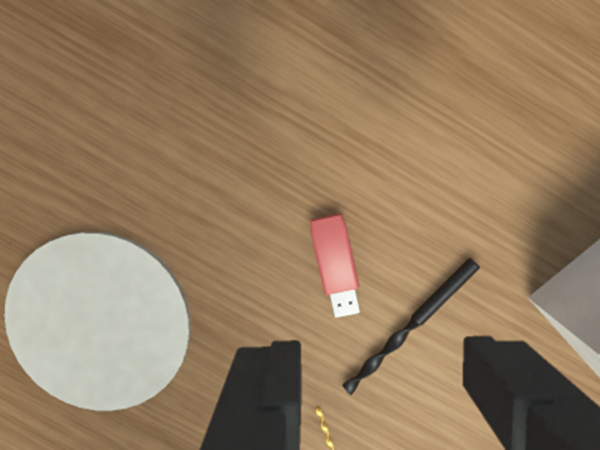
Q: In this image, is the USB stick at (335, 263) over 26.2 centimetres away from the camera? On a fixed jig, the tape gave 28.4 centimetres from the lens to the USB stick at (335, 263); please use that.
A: yep
